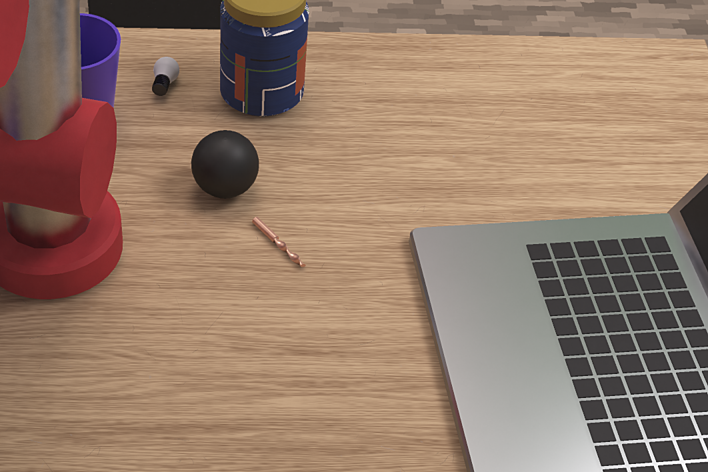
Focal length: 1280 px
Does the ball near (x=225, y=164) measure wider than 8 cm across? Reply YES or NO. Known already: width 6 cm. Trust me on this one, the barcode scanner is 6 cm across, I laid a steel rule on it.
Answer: NO
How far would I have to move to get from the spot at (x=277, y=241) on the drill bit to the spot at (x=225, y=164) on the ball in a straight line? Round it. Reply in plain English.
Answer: I get 8 cm.
